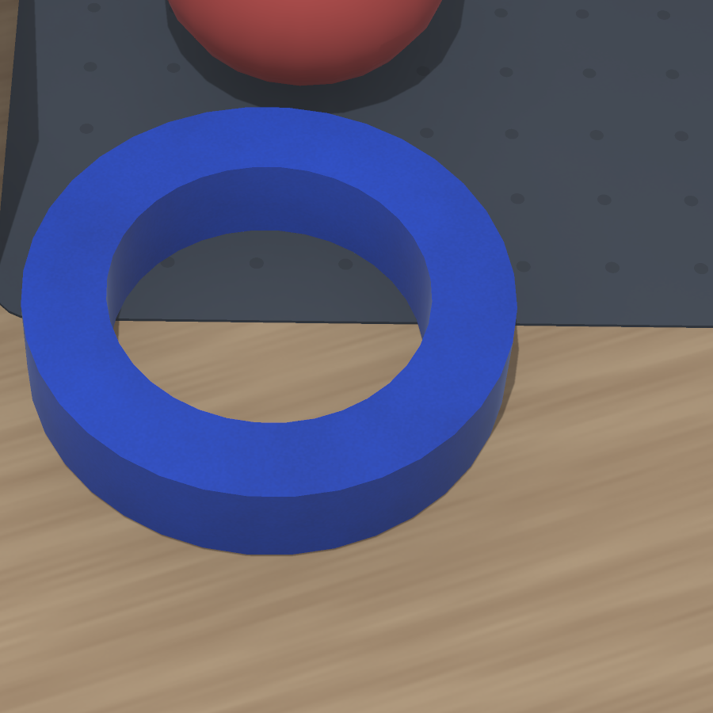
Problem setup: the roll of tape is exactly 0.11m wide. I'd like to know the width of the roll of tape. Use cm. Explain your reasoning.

Real span ≈ 11.0 cm (as stated)
So the width is 11.0 cm.
